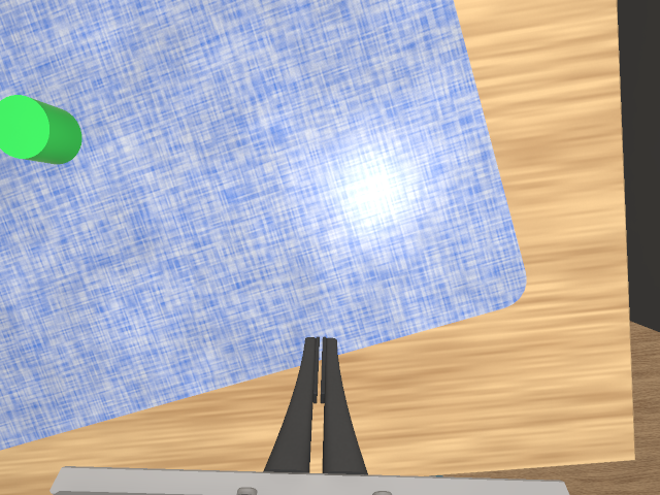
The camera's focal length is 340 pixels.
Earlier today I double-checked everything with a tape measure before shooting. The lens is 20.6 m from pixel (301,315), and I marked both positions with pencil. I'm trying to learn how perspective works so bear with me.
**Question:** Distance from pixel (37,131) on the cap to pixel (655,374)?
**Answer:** ~160.3 cm

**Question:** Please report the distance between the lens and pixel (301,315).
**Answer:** About 20.6 cm, going by the photo. Is 20.6 m a typo?

